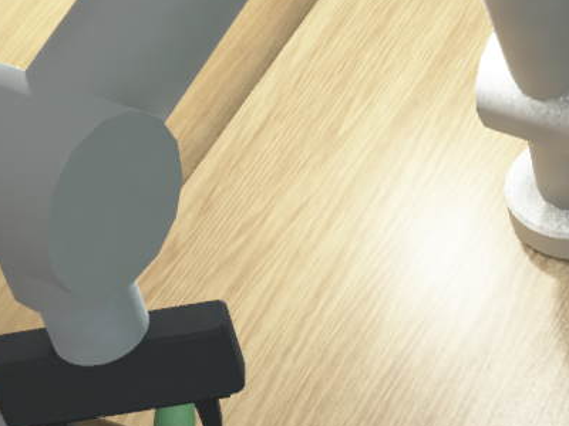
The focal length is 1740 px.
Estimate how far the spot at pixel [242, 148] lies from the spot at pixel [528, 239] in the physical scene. 13.3 in
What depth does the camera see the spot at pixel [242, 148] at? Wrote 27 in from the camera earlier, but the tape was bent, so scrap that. 68.8 in
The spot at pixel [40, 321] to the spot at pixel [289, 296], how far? 9.1 in
